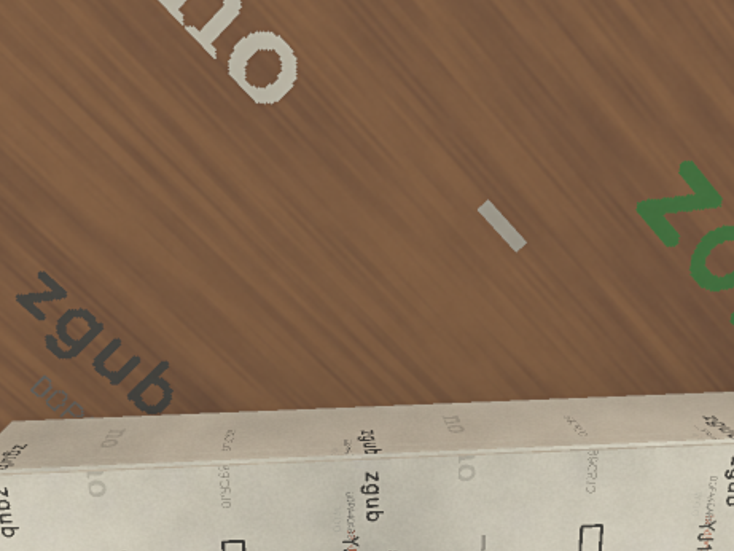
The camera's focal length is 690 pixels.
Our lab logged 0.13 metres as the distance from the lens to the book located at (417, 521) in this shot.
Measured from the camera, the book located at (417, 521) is 0.13 metres away.
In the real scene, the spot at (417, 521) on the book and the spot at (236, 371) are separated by 0.048 metres, point to point.
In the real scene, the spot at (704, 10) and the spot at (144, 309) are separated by 0.124 metres, point to point.
